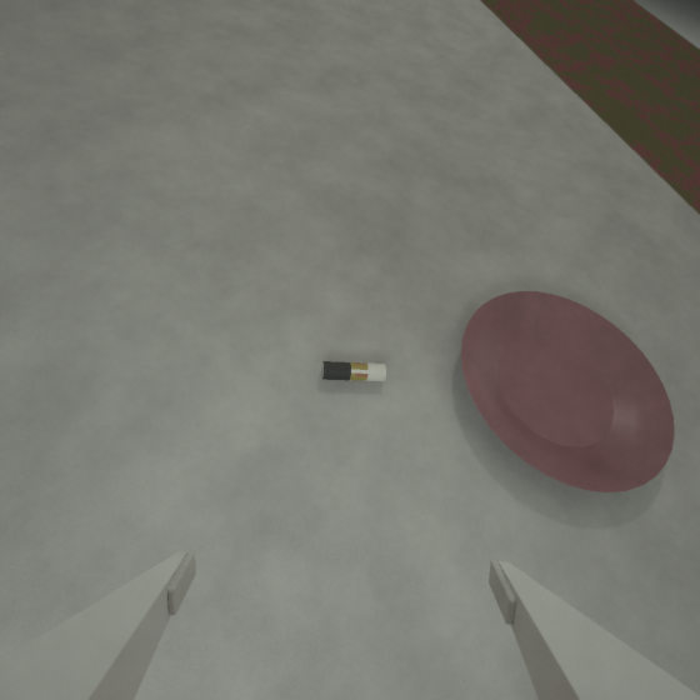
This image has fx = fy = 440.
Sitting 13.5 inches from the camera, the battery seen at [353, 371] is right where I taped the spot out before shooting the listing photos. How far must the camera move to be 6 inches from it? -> That comes to 7.5 inches.
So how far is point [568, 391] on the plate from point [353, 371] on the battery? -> Straight line: 7.7 inches.
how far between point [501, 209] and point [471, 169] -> Straight line: 2.9 inches.
